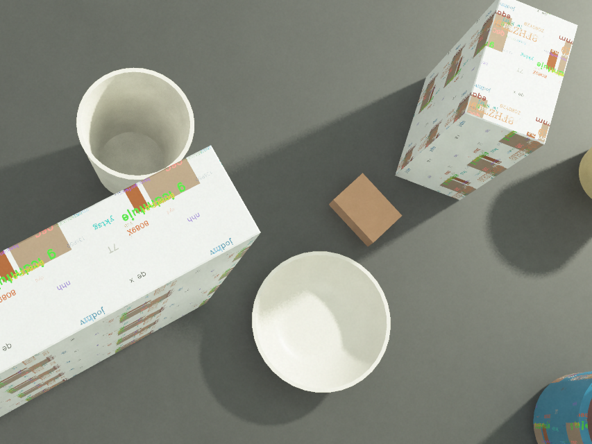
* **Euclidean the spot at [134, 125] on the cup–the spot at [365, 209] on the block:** 198mm
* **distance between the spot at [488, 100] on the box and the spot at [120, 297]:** 315mm
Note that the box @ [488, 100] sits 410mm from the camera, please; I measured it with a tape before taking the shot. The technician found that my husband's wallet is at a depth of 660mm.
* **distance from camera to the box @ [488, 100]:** 410mm
